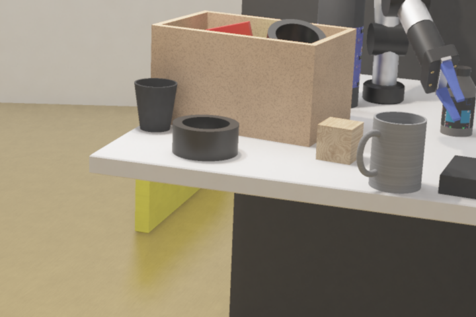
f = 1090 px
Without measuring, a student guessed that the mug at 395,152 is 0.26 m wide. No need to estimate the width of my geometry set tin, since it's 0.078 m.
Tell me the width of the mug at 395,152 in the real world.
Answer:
0.1 m
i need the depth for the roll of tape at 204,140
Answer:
1.67 m
